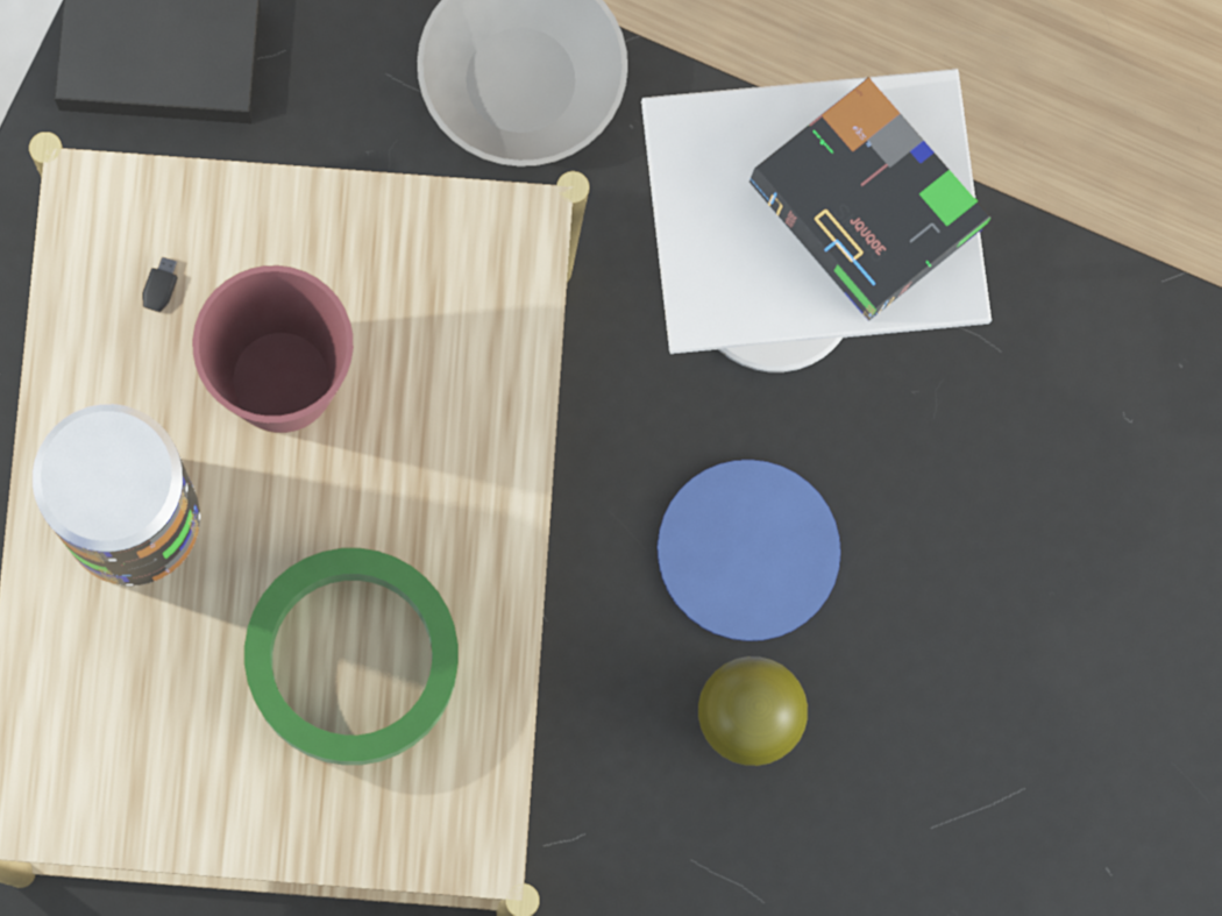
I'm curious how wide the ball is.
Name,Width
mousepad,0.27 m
0.06 m.
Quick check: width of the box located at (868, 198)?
0.09 m.
